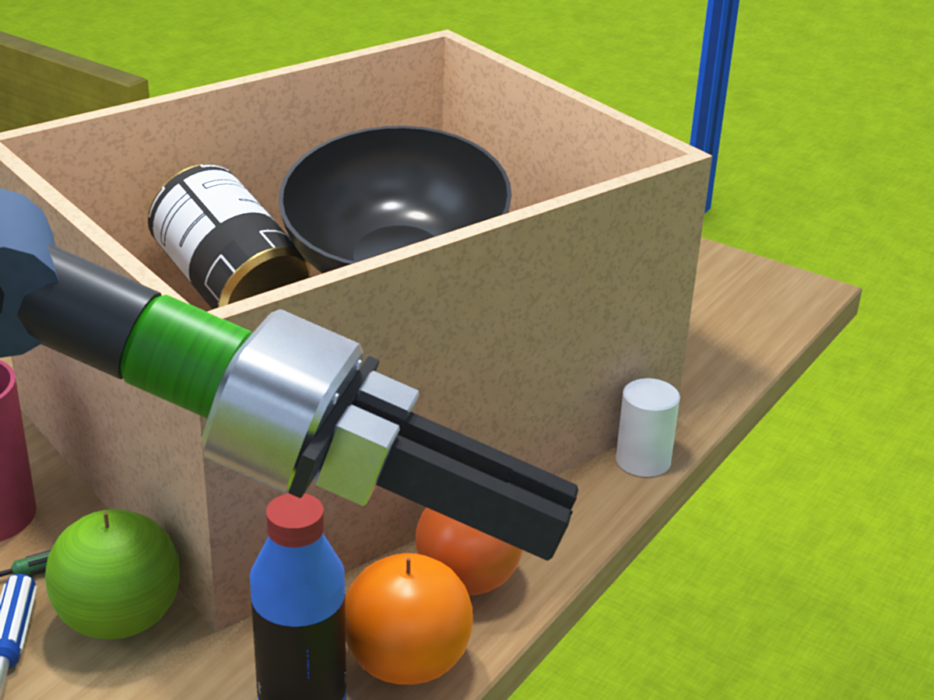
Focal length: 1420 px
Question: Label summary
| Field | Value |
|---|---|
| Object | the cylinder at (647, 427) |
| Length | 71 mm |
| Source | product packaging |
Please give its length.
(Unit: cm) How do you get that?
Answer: Actual span ≈ 7.1 cm (given)
Answer: 7.1 cm
